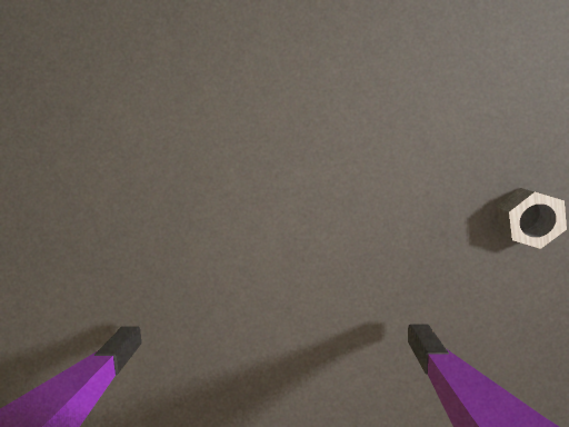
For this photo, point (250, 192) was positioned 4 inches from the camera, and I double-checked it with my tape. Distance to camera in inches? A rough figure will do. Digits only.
4
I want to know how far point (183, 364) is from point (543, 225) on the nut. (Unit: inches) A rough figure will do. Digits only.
4
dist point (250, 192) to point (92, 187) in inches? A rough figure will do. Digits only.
2
